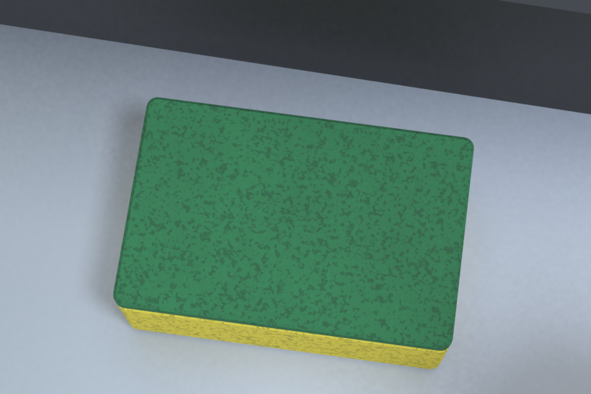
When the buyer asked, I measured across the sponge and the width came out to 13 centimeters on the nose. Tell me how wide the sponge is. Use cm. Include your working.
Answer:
Physical size ≈ 13.0 cm, as given
Answer: 13.0 cm
